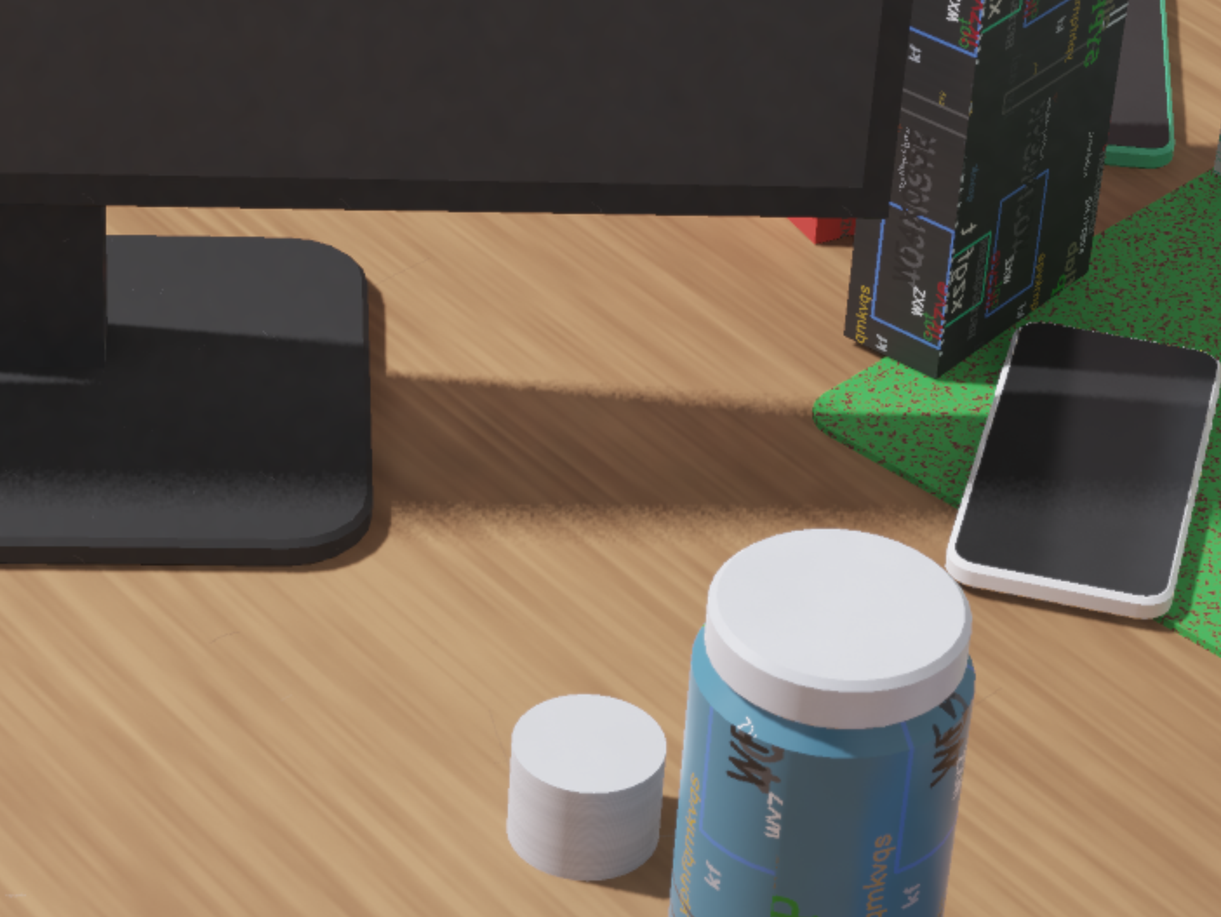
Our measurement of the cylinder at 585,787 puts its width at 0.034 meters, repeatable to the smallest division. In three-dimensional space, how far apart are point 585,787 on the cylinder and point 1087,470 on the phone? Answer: Roughly 0.203 meters.
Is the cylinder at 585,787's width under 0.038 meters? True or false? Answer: True.
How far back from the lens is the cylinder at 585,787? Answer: Roughly 0.904 meters.
